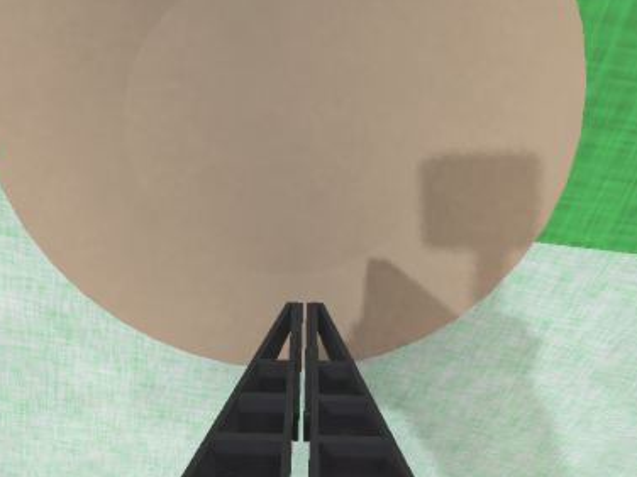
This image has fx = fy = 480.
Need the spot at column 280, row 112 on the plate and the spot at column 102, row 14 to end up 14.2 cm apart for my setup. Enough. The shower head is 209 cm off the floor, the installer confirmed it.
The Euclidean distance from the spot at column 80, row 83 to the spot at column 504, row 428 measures 35.1 cm.
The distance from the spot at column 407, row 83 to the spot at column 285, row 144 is 6.4 cm.
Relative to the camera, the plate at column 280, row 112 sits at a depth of 22.5 cm.
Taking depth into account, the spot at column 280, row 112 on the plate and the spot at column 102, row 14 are 8.4 cm apart.
